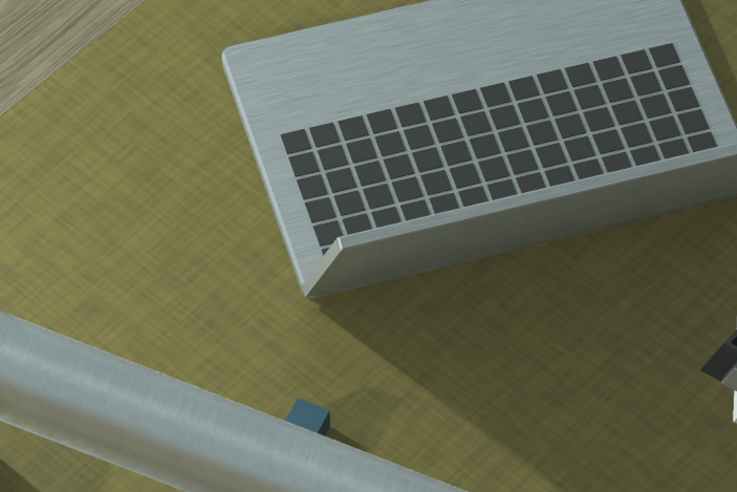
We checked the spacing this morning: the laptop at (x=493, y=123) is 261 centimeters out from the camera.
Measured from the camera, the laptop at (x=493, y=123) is 261 centimeters away.
